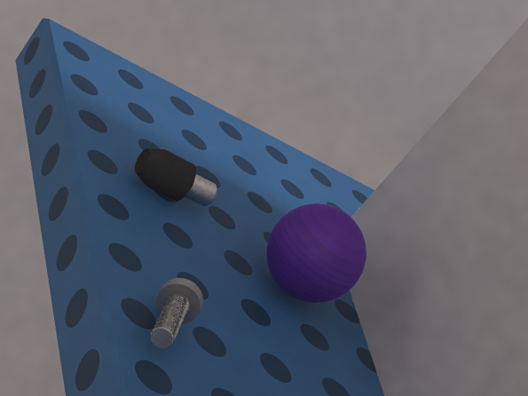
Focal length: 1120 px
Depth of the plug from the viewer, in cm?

44.3

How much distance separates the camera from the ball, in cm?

43

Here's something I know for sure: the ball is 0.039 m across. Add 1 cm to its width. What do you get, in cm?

4.9

